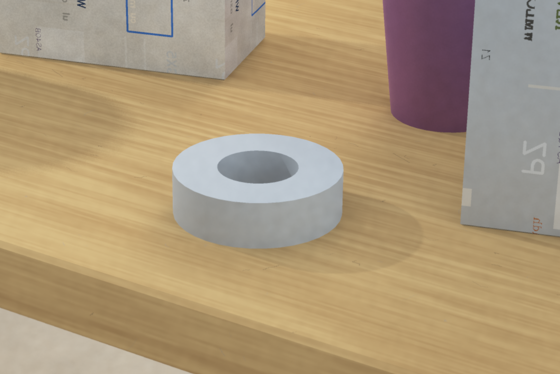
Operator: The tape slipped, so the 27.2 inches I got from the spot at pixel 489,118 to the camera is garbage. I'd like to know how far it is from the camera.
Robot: 23.6 inches
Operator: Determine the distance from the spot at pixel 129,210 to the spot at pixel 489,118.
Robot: 5.8 inches
